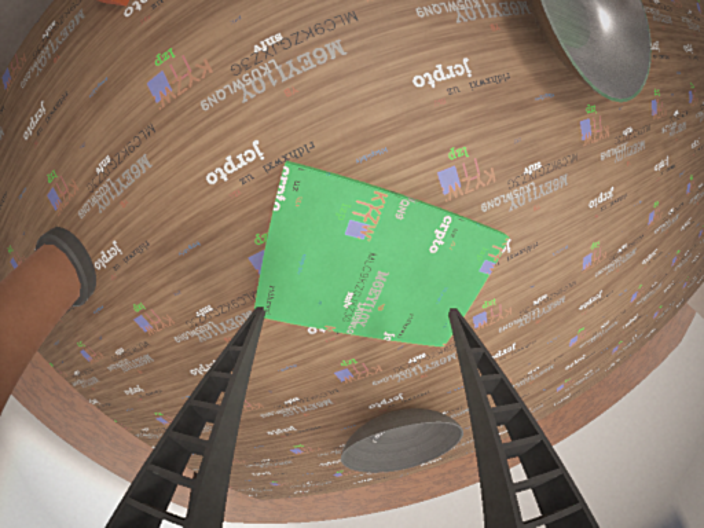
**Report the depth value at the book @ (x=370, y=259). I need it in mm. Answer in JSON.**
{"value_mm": 230}

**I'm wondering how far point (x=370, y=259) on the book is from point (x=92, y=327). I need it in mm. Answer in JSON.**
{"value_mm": 351}

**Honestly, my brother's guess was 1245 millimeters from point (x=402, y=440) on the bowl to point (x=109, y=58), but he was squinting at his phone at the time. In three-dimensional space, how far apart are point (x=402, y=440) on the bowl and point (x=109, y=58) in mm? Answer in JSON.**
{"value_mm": 612}

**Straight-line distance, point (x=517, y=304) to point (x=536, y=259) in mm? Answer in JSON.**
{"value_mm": 61}

